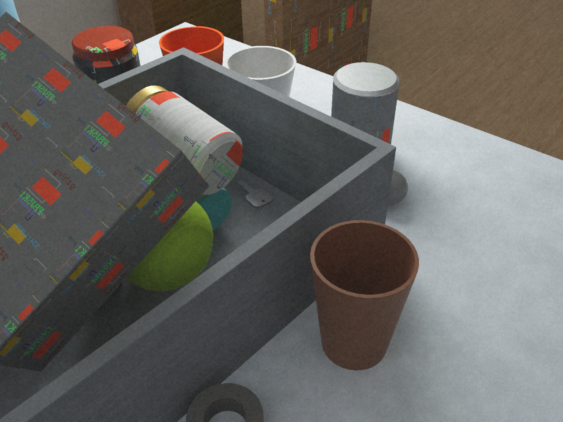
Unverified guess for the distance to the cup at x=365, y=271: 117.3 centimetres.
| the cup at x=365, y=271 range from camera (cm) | 50.1 |
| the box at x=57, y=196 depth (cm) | 39.9 |
